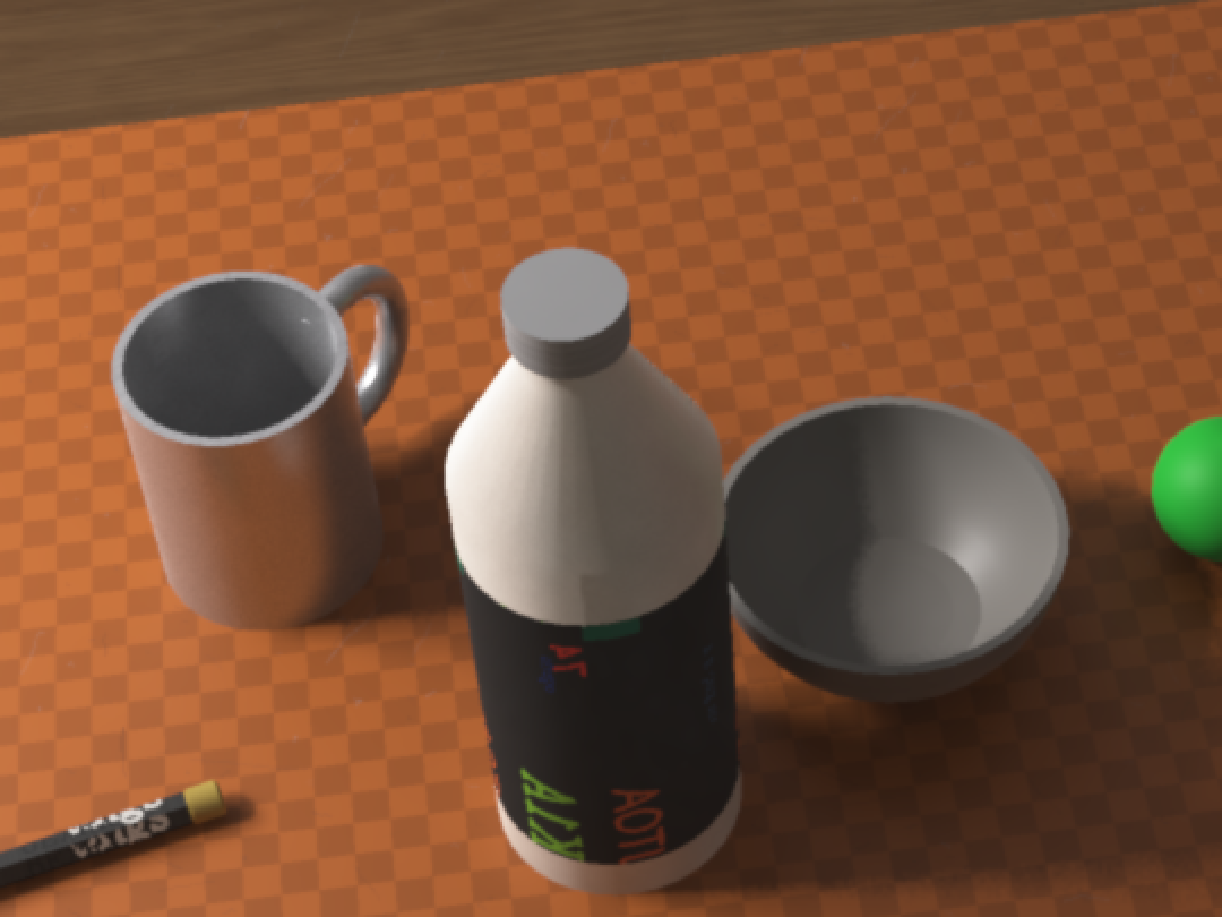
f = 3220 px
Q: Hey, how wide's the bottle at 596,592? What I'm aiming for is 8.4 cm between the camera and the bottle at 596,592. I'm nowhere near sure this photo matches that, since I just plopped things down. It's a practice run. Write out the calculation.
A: Depth ≈ 80.5 cm
Edges: (462, 580), (728, 562)
Size in pixels = √((728 - 462)² + (580 - 562)²) = 267 px
Actual size = depth × size in pixels / focal length = 80.5 × 267 / 3220 = 6.7 cm
